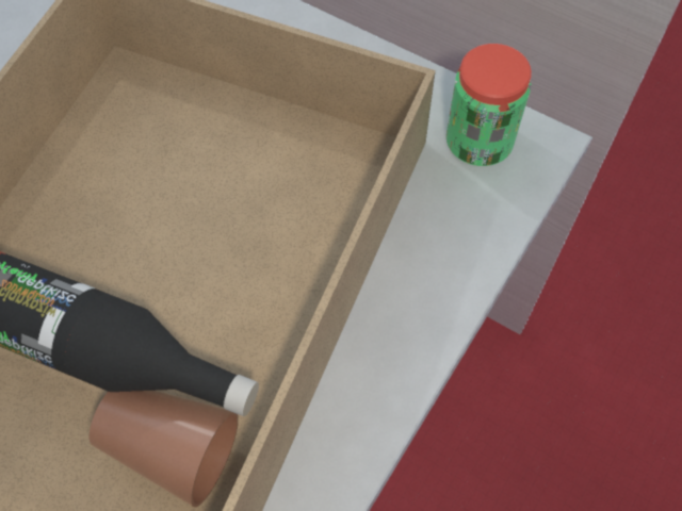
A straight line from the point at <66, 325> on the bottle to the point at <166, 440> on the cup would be 12 cm long.
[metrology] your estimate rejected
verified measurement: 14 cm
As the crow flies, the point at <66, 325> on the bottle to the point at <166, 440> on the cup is 14 cm.
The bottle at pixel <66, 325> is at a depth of 74 cm.
